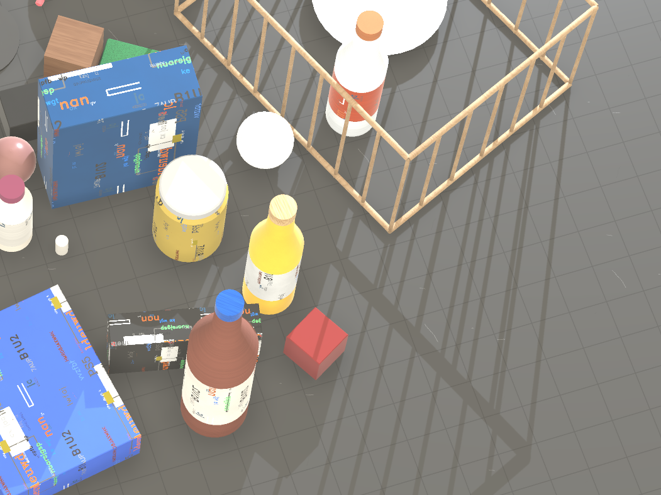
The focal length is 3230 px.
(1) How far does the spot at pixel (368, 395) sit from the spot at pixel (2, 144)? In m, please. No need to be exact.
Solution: They're about 0.5 m apart.
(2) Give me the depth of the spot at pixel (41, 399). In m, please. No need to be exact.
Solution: I'd estimate 3.6 m.
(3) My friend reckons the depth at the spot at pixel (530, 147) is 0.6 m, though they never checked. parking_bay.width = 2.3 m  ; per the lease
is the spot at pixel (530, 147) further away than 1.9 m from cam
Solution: yes
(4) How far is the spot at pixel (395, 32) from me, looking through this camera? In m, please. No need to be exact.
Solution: Its depth is about 3.8 m.
